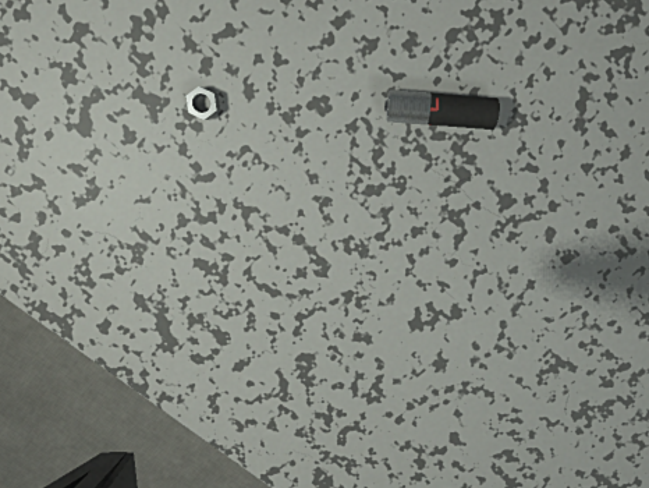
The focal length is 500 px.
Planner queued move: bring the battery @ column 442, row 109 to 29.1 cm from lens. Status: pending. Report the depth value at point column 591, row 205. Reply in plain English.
Roughly 23.4 cm from the viewpoint.
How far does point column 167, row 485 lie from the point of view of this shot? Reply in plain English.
It's 113.7 cm away.
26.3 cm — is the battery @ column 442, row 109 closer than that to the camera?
yes
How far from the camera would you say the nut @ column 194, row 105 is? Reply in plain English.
Its depth is about 23.5 cm.
